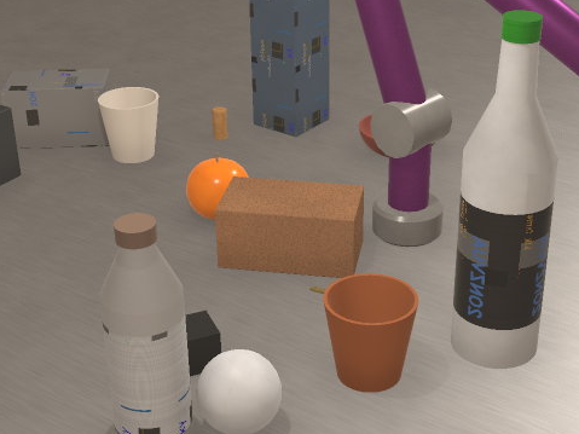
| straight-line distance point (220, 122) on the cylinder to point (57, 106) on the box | 0.202 m |
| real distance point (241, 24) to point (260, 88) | 0.437 m |
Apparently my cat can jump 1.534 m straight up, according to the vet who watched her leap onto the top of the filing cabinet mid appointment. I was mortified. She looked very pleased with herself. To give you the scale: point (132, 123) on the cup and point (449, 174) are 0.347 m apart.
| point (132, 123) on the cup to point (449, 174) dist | 0.347 m |
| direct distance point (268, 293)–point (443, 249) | 0.178 m |
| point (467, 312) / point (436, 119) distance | 0.213 m |
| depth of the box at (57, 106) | 1.181 m |
